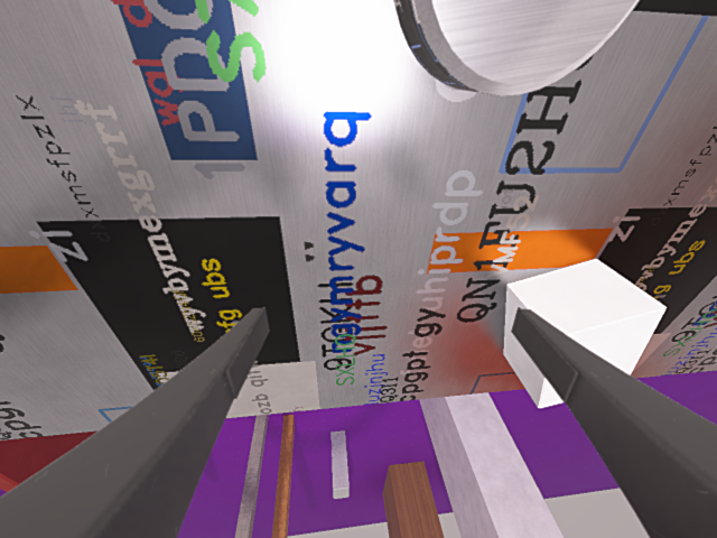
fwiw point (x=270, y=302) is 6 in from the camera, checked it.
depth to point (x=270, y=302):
6 in
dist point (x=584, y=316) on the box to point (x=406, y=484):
84 in
